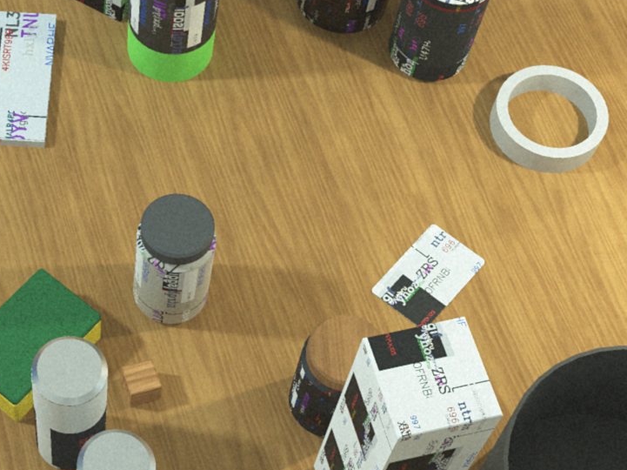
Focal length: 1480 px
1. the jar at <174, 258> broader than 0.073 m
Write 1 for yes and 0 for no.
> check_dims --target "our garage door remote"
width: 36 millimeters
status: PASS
0.
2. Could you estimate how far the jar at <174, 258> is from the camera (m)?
1.094
